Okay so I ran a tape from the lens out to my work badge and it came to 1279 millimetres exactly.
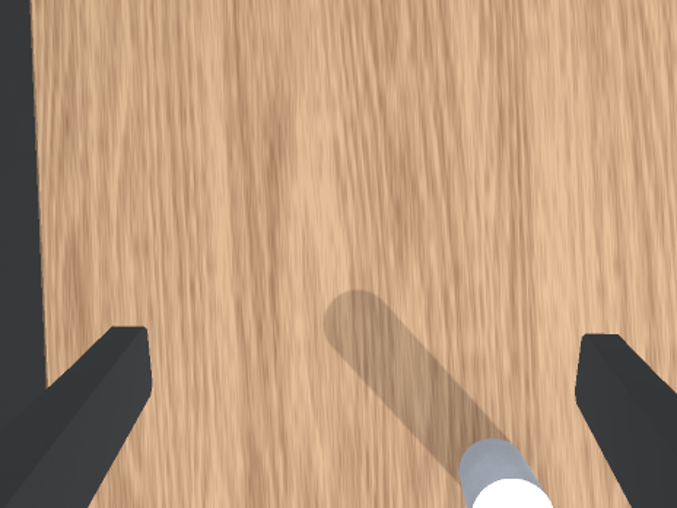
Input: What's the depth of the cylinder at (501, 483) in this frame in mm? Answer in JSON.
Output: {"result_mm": 221}
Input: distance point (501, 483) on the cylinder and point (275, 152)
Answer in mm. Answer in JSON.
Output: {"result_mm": 155}
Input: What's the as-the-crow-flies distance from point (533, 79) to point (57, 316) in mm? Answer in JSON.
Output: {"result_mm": 222}
